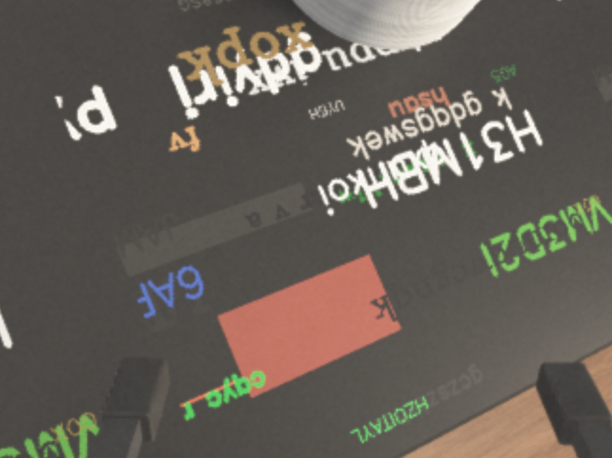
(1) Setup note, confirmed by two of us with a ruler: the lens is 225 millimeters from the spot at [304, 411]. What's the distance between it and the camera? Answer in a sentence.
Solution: The z-distance from the camera to the spot at [304, 411] is 225 millimeters.
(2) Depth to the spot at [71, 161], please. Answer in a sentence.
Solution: The camera sees the spot at [71, 161] at a depth of 224 millimeters.
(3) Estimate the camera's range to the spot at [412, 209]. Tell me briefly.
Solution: The scene depth at the spot at [412, 209] is 253 millimeters.
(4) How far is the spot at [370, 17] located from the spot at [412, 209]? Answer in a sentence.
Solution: From the spot at [370, 17] to the spot at [412, 209] it is 69 millimeters.
